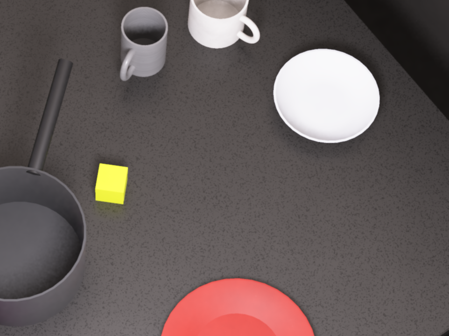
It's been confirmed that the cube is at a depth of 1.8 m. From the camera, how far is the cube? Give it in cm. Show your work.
Depth ≈ 180.0 cm (from the question)
Answer: 180.0 cm
